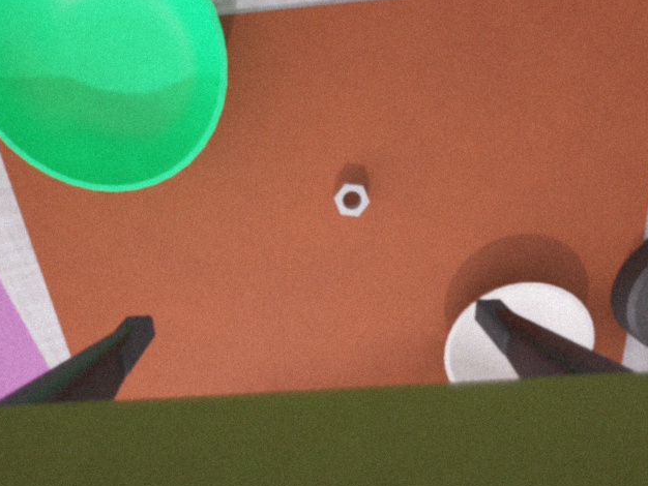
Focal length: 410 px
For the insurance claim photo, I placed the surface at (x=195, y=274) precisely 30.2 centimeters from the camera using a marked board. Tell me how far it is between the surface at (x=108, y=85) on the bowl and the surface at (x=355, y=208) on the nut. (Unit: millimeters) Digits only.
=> 173
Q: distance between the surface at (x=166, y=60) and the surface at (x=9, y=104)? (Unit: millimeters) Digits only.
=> 89
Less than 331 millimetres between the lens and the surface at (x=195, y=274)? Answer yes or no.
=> yes
